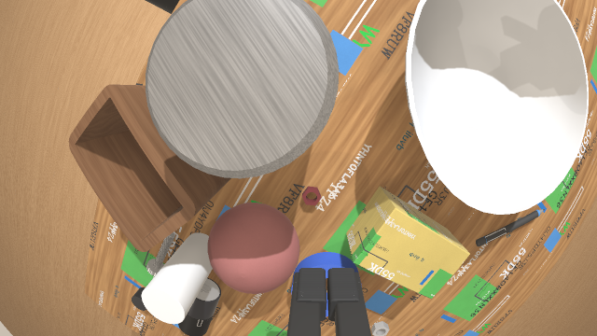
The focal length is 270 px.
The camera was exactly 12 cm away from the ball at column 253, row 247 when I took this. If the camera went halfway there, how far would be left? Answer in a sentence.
That comes to 6 cm.
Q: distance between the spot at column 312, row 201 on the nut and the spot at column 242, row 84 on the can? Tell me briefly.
10.5 cm
